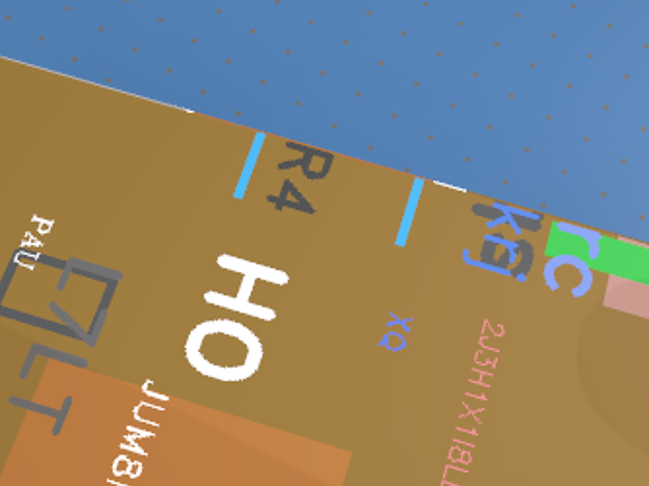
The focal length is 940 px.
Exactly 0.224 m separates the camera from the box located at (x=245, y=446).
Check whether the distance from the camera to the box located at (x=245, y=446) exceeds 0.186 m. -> yes
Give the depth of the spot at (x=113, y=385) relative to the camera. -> ~0.229 m
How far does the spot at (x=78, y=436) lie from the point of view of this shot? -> ~0.224 m
